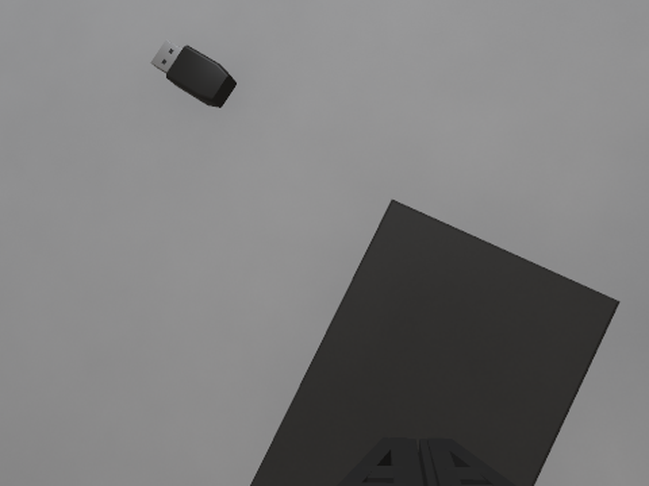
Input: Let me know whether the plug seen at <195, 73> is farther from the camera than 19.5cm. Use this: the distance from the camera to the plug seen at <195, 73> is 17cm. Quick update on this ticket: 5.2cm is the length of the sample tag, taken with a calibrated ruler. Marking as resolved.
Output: No.
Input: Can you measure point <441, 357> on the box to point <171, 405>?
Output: 10.6cm
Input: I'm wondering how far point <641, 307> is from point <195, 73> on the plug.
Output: Straight line: 15.8cm.
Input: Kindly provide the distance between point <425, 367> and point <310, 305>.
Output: I get 6.6cm.
